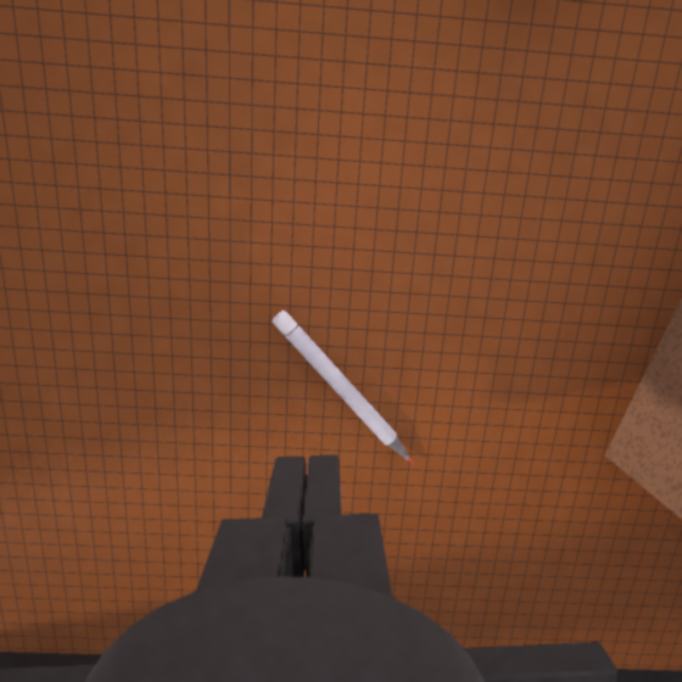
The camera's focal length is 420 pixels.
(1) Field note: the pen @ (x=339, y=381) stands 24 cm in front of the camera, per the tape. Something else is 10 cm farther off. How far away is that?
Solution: 34 cm
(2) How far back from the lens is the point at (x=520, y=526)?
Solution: 28 cm
